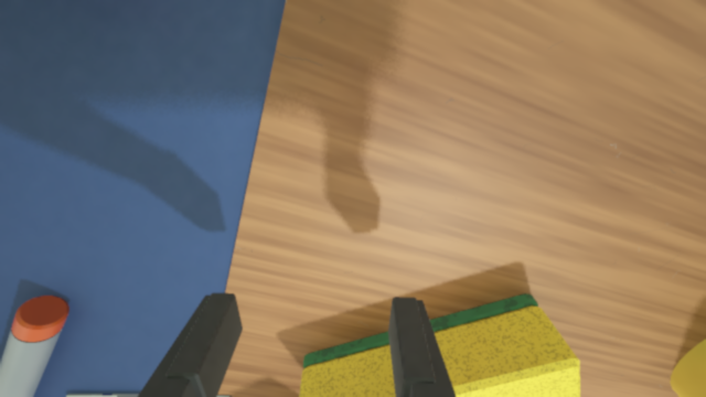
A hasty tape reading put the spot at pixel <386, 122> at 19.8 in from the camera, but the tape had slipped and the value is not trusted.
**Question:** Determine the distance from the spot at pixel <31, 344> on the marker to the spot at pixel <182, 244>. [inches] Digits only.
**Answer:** 2.9

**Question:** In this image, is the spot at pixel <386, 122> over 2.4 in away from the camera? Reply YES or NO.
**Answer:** YES

